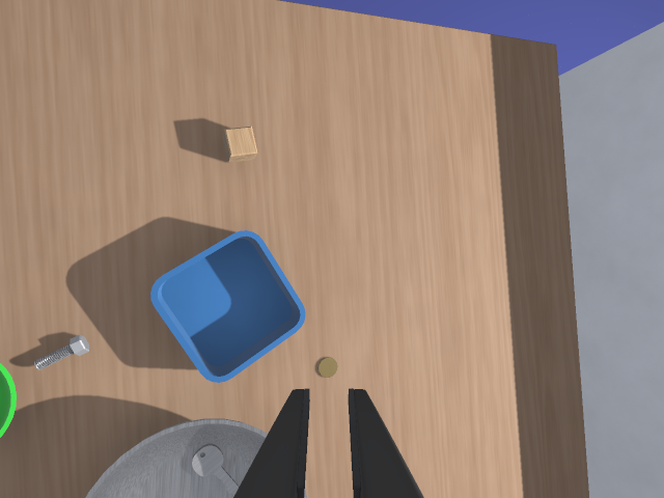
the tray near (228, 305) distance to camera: 12.6 inches
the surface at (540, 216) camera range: 17.4 inches
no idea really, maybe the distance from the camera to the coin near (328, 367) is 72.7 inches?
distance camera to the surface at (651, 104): 18.3 inches
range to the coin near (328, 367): 13.7 inches
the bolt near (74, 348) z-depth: 10.8 inches
